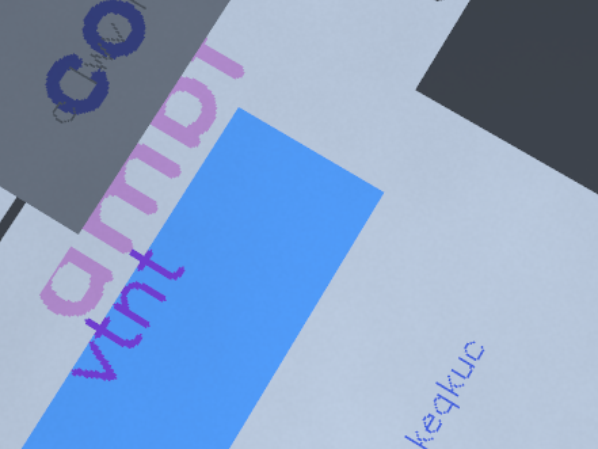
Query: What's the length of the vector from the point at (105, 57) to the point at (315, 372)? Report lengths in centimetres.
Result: Roughly 6.5 cm in a straight line.
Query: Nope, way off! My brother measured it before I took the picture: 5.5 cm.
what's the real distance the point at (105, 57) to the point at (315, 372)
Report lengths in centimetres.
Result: 5.5 cm, going by the figure you gave.
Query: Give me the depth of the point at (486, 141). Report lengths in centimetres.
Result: The depth is 13.7 cm.
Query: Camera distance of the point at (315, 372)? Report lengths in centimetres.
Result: 13.5 cm from the camera.
